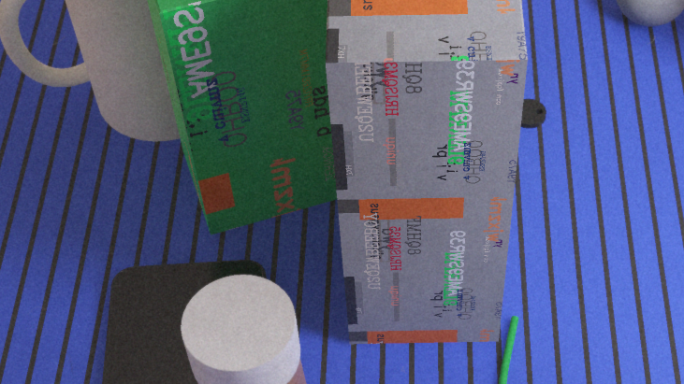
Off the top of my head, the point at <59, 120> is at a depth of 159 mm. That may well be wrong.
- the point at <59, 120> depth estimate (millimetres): 682
